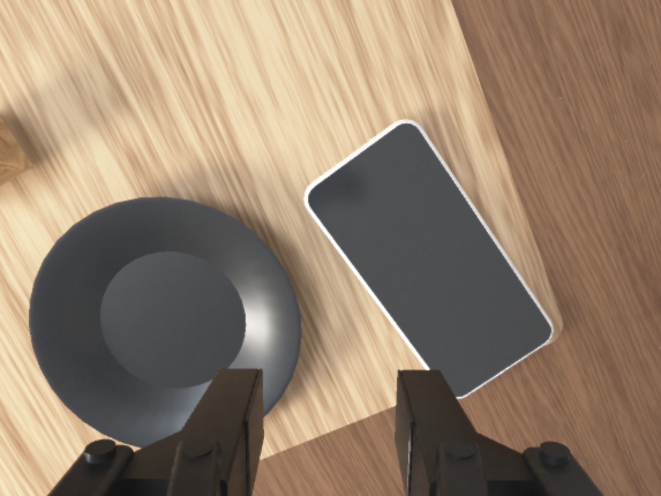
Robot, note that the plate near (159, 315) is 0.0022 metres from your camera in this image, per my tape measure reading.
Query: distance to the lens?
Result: That 0.0022 metres doesn't fit this picture. I'd estimate 0.333 metres.
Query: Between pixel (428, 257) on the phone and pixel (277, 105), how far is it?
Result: I get 0.119 metres.
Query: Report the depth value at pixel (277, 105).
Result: I'd estimate 0.312 metres.
